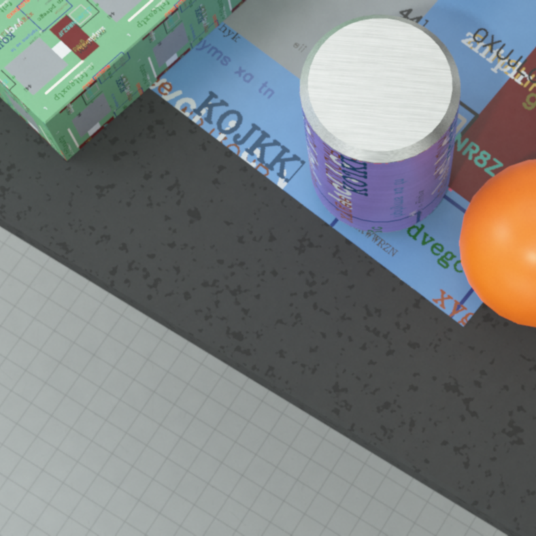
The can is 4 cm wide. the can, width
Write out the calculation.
True size = 4.0 cm (your figure)
Answer: 4.0 cm
